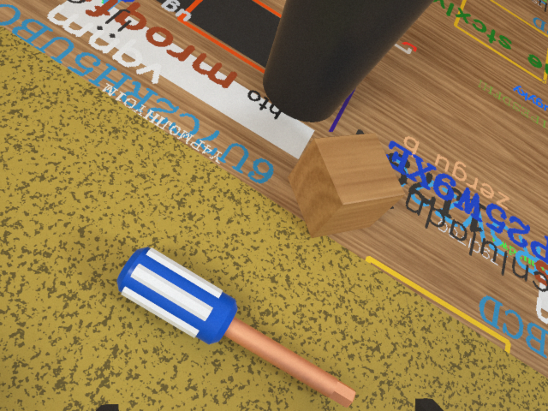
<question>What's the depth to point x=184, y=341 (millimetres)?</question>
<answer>220 mm</answer>
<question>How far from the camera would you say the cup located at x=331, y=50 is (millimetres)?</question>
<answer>255 mm</answer>
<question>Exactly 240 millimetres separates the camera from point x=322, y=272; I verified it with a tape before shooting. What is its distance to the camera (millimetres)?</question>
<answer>240 mm</answer>
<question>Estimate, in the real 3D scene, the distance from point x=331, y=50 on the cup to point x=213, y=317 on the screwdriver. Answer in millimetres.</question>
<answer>136 mm</answer>
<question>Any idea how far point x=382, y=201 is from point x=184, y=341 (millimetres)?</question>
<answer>110 mm</answer>
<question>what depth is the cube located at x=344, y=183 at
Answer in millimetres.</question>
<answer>224 mm</answer>
